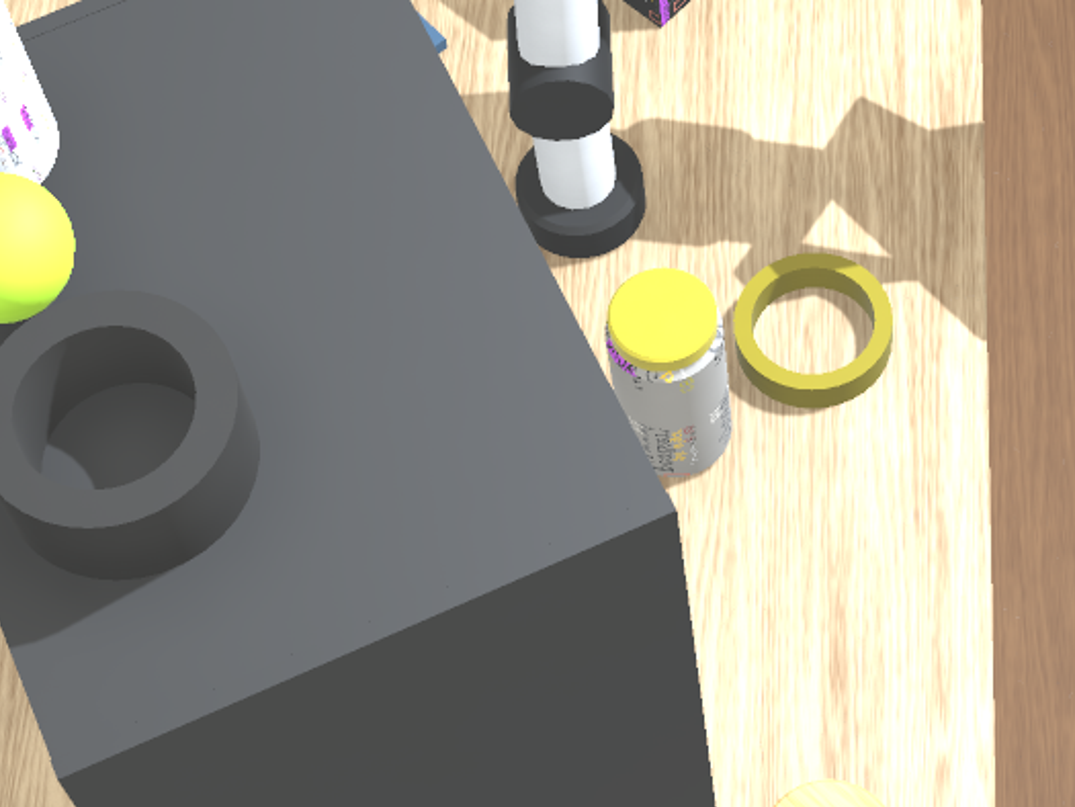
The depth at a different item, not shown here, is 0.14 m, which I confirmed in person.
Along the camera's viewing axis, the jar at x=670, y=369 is 1.68 m out.
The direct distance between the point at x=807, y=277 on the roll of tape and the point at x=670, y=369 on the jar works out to 0.19 m.
